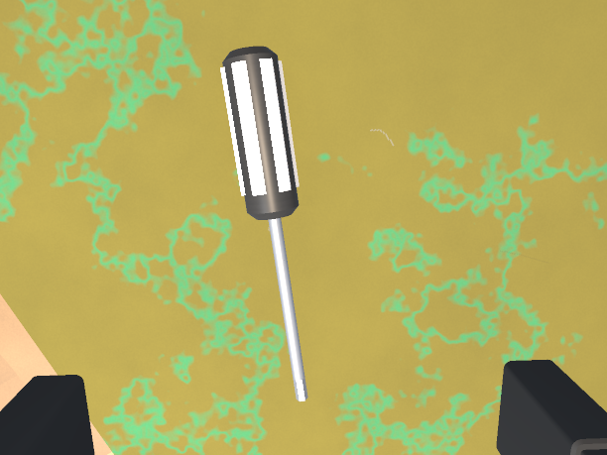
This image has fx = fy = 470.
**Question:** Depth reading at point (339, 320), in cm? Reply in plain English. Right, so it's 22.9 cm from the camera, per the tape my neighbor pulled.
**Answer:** No need to estimate: it's 22.9 cm.

